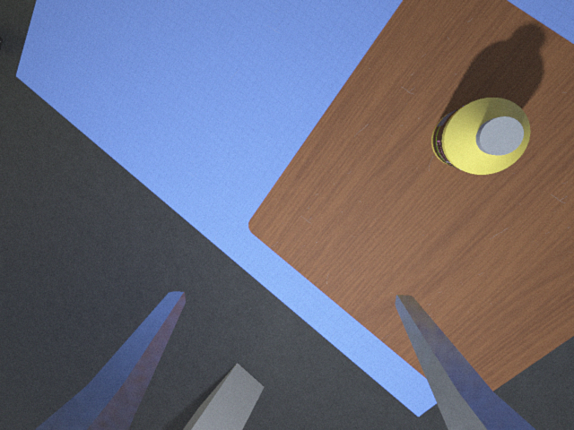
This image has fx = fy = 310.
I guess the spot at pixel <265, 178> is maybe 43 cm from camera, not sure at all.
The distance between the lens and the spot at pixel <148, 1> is 47 cm.
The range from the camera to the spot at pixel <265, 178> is 47 cm.
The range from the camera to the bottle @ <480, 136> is 25 cm.
